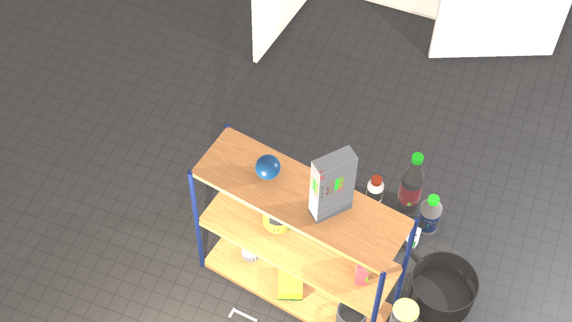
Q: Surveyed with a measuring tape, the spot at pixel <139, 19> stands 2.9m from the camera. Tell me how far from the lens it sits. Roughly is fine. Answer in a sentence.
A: No need to estimate: it's 2.9m.
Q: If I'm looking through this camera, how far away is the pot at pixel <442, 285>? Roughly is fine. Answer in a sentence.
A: That's 2.4m.
